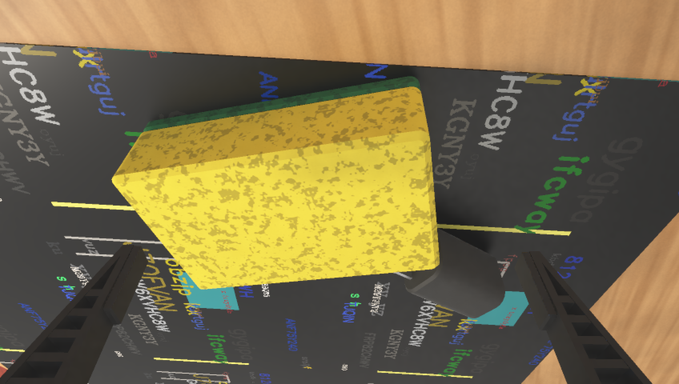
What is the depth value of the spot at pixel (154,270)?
0.232 metres
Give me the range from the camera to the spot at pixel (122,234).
0.21 metres
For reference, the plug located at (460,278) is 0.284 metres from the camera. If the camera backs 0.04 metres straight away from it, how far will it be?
0.324 metres
